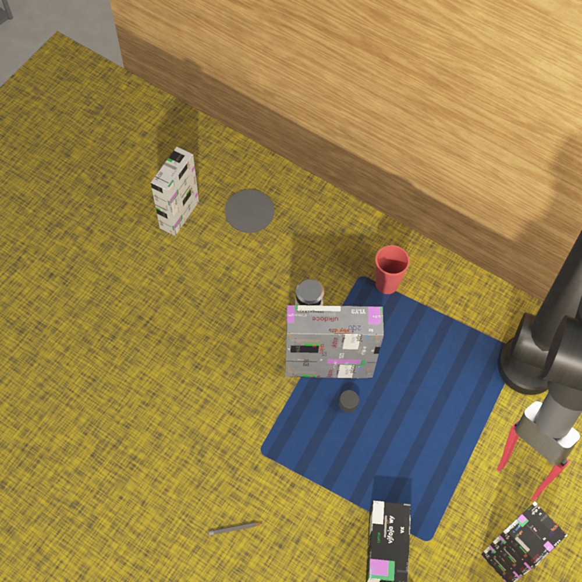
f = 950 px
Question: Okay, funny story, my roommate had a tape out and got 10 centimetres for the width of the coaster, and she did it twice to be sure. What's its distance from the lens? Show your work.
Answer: Physical span ≈ 10.0 cm (given)
Edge pixels: (224, 211), (273, 211)
Apparent span = 273 - 224 = 49 px
Distance = focal length * physical span / apparent span = 950 * 10.0 / 49 = 193.9 cm
